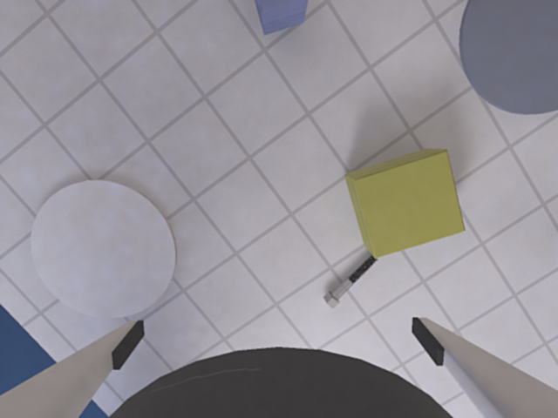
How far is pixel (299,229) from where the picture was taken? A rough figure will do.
8 in
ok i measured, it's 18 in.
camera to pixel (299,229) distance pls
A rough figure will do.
18 in
